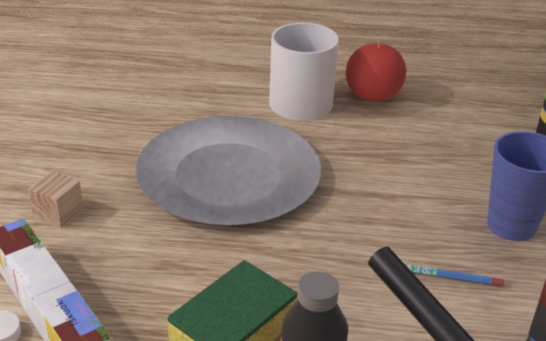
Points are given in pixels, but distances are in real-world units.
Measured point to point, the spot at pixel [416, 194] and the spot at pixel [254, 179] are 0.186 m apart.
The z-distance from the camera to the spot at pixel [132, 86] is 1.117 m.
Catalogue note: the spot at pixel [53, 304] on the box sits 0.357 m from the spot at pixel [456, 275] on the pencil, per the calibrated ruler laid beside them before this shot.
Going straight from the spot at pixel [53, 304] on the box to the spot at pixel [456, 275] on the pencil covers 0.357 m.
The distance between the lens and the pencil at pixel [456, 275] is 0.748 m.
